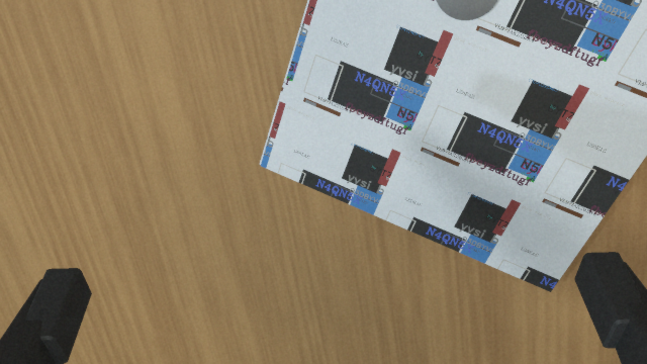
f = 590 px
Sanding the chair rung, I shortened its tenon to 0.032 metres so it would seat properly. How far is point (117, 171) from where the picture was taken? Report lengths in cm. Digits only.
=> 31.8
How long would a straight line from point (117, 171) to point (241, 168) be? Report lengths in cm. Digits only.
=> 7.4
